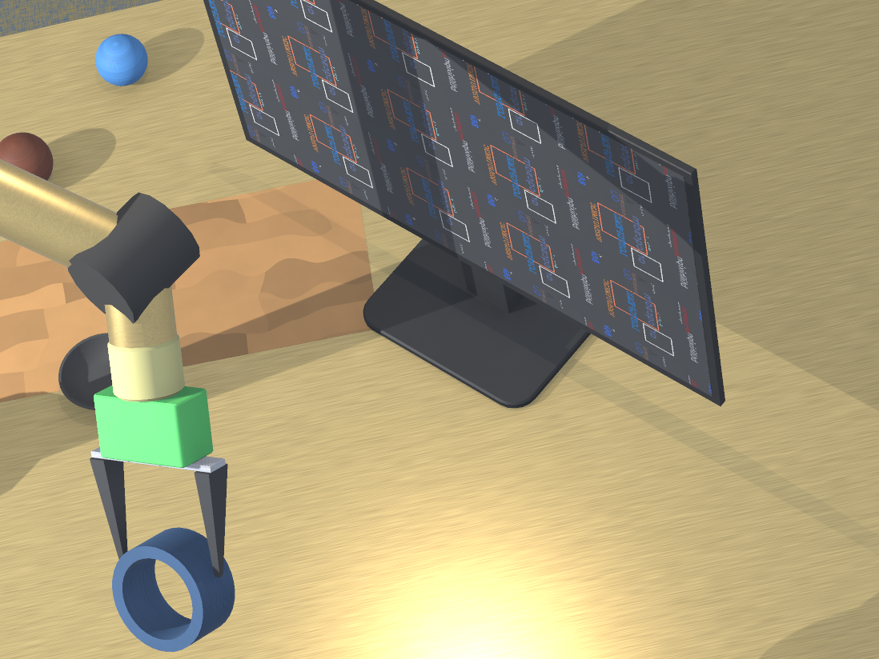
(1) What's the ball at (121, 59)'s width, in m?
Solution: 0.06
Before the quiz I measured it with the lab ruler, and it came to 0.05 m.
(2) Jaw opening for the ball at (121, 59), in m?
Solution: 0.05
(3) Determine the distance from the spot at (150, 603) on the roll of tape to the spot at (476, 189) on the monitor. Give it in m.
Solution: 0.5
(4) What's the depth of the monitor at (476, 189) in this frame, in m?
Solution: 2.82
